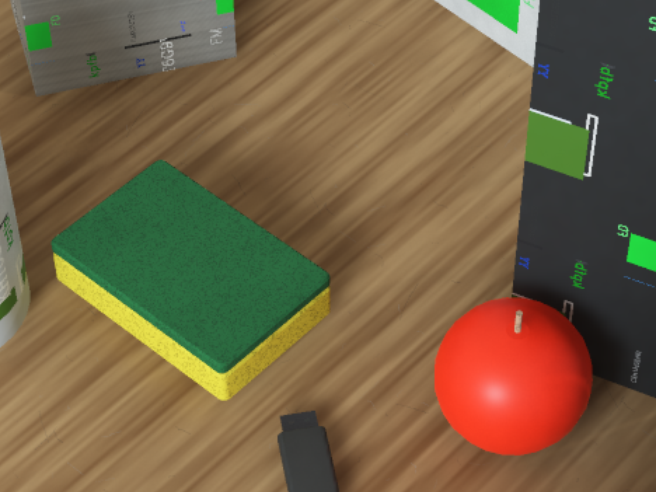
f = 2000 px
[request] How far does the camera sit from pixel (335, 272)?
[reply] 83.7 cm.
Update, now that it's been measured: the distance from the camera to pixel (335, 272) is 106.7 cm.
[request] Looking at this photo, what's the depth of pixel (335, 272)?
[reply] 106.7 cm.
